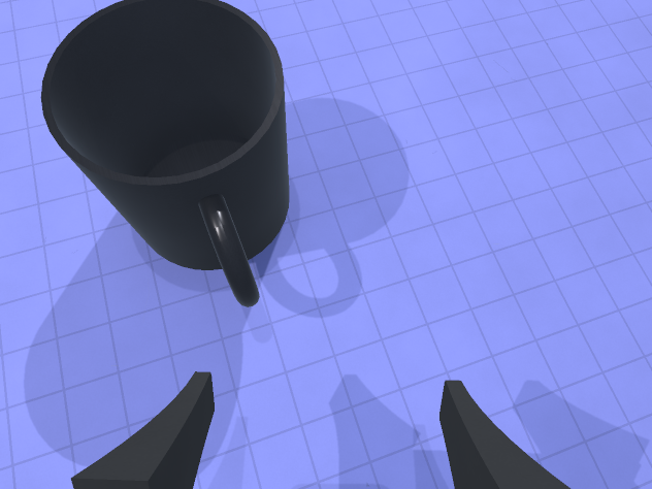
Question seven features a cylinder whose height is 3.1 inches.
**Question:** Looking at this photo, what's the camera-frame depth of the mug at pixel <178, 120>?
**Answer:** 10 inches

